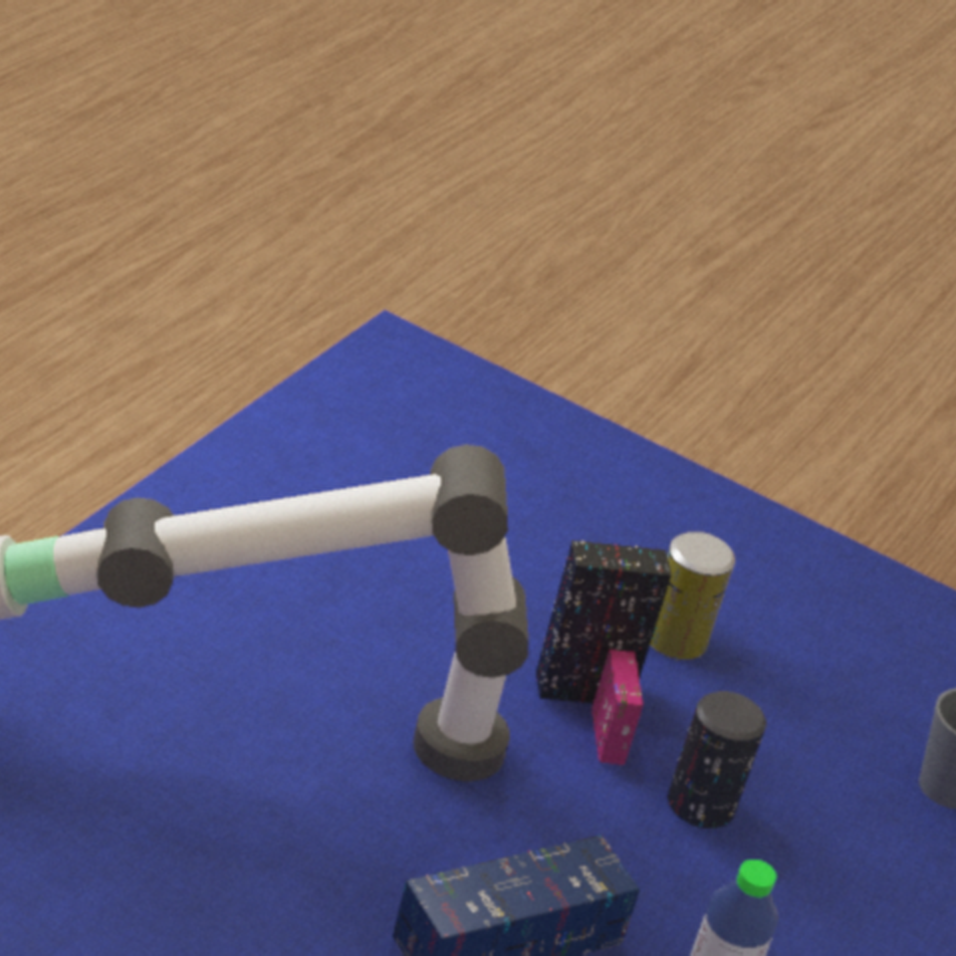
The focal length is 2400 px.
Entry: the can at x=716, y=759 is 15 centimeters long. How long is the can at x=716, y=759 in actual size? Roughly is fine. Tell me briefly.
15 centimeters, as you mentioned.
